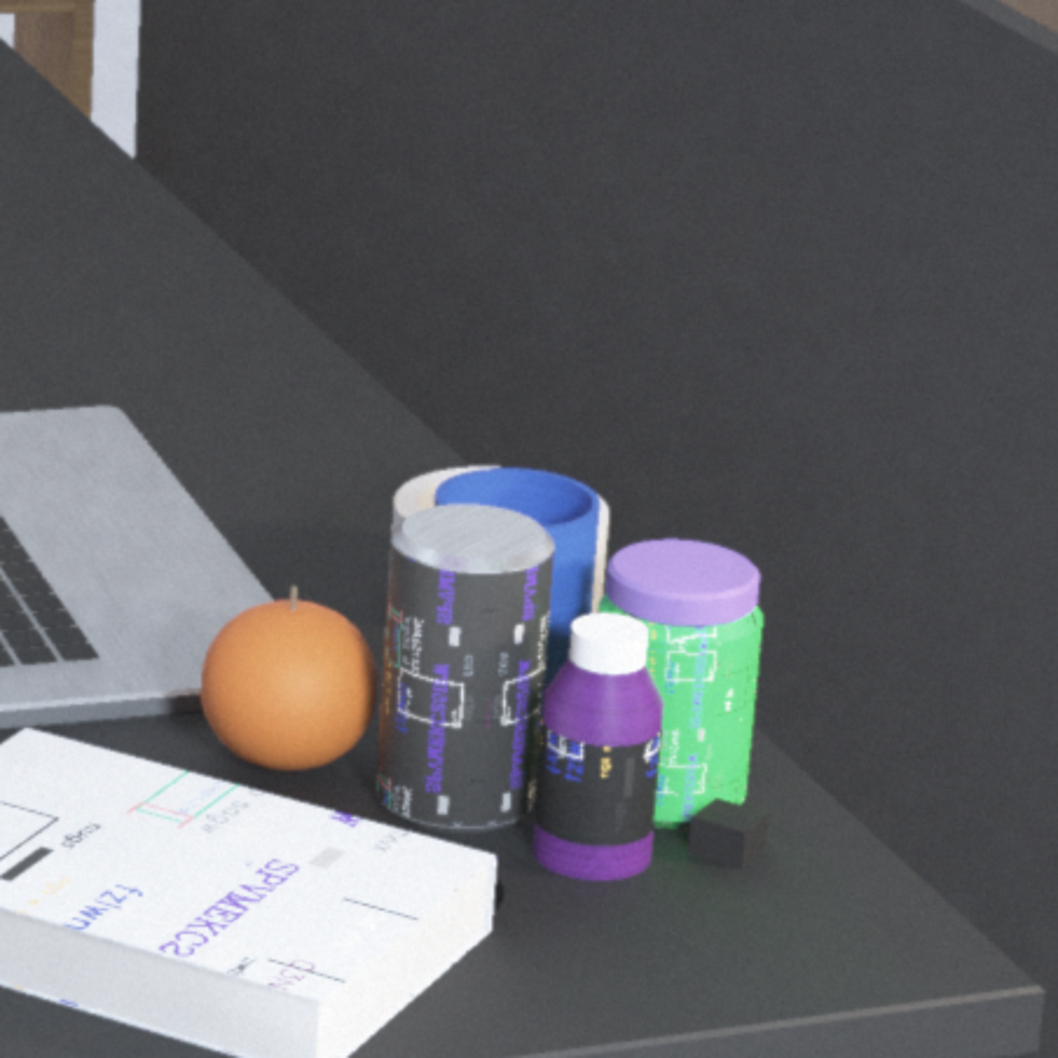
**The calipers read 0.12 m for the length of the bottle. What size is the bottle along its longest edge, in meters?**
0.12 m

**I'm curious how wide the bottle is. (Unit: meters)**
0.05 m

